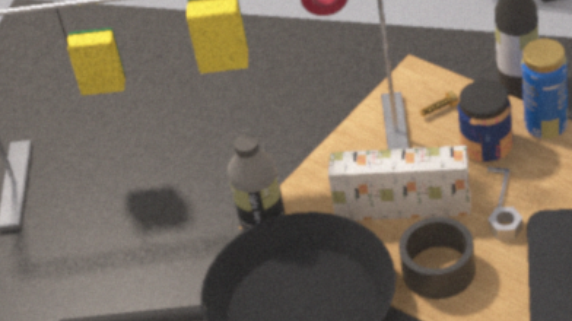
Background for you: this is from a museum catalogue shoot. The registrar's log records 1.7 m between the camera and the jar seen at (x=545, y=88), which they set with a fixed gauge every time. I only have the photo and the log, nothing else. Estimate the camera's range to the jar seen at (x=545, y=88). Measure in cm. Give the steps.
Distance: about 170.0 cm, as given
So the depth is 170.0 cm.
